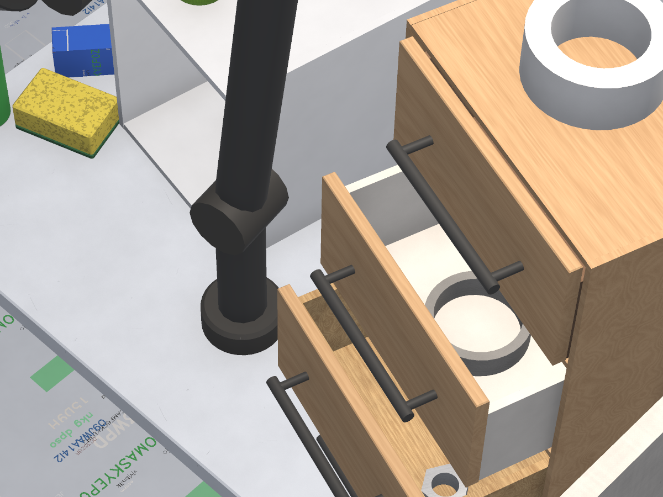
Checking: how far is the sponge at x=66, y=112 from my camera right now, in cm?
It's roughly 224 cm from the lens.
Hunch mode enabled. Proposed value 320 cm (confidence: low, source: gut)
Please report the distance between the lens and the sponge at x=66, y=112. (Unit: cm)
I'd say 224 cm.
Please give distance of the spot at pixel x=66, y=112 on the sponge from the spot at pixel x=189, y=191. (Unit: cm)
It's about 16 cm.
